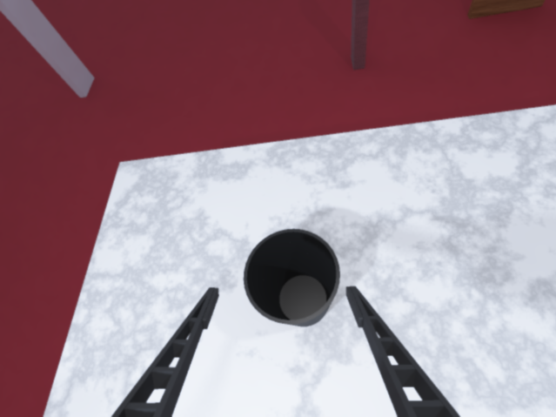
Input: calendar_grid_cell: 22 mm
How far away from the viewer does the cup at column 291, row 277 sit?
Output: The cup at column 291, row 277 has a depth from the camera of 344 mm.
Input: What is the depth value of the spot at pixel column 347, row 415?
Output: The scene depth at the spot at pixel column 347, row 415 is 279 mm.
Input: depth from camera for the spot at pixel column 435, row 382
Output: The camera is separated from the spot at pixel column 435, row 382 by 279 mm.
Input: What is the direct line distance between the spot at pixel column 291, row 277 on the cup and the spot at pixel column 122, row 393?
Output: A straight line from the spot at pixel column 291, row 277 on the cup to the spot at pixel column 122, row 393 would be 212 mm long.
